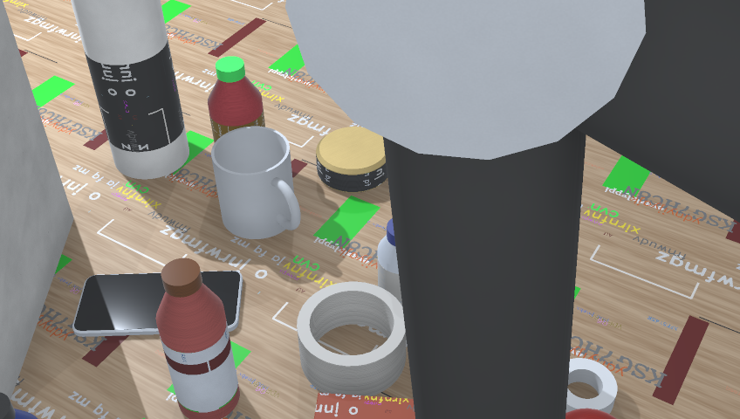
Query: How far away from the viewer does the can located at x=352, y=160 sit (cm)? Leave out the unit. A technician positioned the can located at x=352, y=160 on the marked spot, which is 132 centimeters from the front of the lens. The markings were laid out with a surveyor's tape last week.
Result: 132
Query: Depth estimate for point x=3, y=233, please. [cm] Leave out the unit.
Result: 105.7
